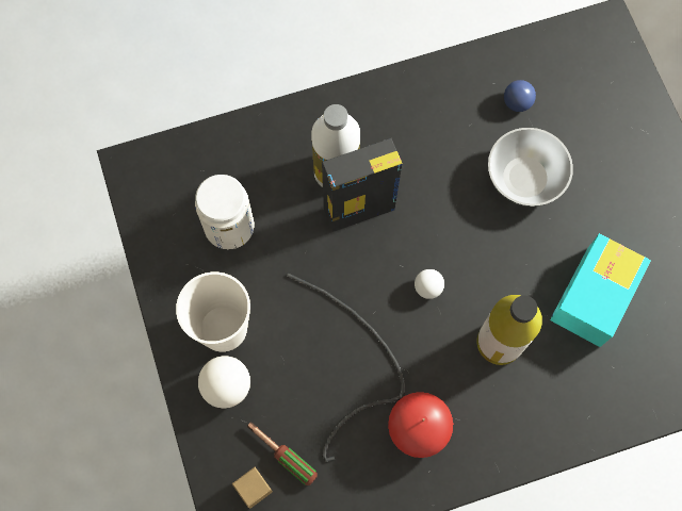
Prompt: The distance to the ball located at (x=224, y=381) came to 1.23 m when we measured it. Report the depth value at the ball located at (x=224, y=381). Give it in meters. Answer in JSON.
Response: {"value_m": 1.23}

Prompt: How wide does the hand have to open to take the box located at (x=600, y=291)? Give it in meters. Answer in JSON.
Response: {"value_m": 0.08}

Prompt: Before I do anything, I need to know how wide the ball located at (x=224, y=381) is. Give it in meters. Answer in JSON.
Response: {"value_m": 0.06}

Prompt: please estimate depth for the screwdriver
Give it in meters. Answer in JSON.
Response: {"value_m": 1.25}

